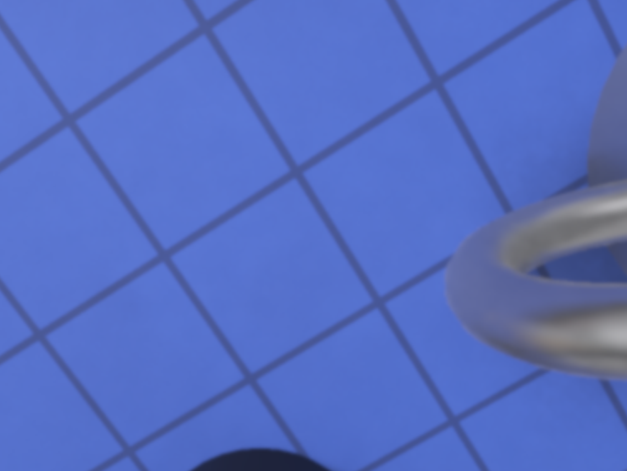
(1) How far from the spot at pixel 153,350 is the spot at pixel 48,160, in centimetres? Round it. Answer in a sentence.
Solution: That's roughly 4 cm.
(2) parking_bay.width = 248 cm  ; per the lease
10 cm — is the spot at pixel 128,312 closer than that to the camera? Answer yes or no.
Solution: No.
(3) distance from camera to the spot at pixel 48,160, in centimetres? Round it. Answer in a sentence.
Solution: That's 14 cm.
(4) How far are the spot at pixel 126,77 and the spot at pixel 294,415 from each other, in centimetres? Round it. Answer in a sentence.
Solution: That's roughly 7 cm.
